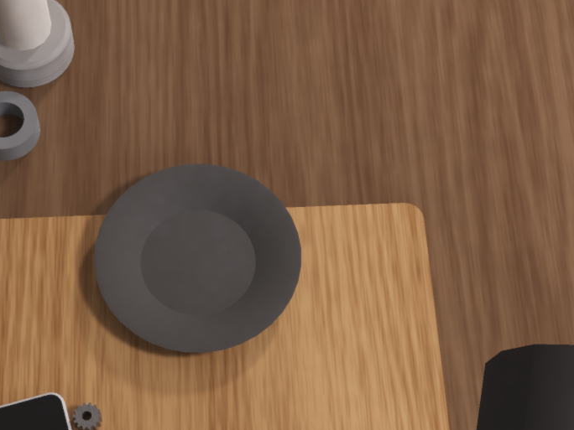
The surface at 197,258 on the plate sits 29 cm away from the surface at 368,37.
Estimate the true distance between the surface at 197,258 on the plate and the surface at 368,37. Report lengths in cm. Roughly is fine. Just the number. 29
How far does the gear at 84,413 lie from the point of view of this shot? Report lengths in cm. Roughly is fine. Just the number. 115
